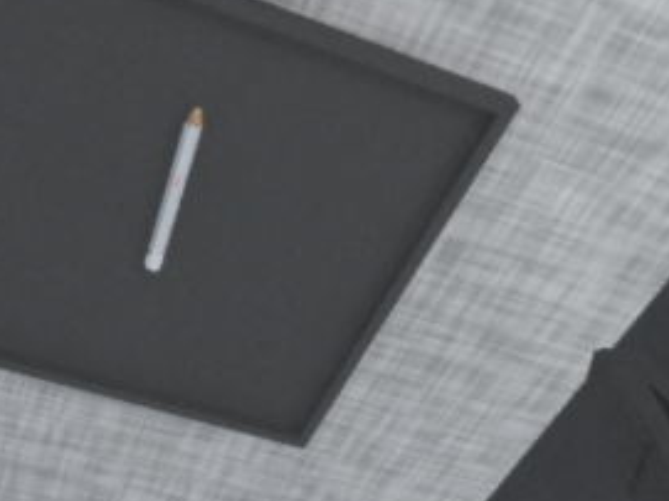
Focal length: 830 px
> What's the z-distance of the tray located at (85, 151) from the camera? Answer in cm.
38 centimeters
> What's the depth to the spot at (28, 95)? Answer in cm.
36.1 centimeters
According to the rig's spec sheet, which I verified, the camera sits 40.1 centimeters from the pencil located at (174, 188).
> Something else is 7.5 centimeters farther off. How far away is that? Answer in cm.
47.6 centimeters
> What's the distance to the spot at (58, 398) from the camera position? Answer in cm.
48.6 centimeters
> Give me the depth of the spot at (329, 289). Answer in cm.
45.6 centimeters
